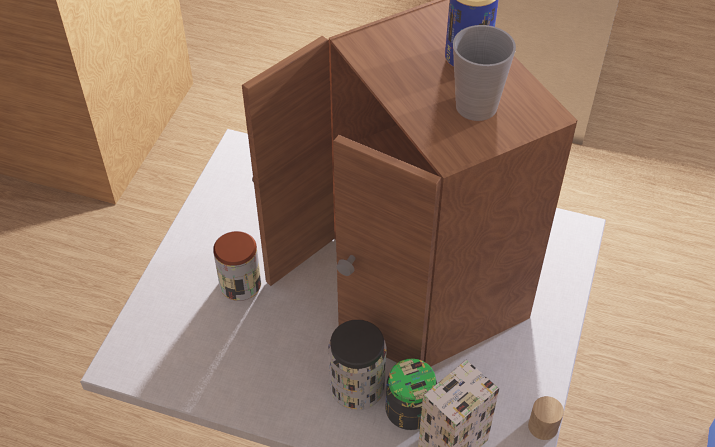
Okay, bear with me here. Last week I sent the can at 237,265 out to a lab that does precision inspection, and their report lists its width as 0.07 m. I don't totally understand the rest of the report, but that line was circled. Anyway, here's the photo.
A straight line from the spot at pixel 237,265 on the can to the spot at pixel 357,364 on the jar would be 0.28 m long.
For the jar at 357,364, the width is 0.08 m.
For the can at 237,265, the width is 0.07 m.
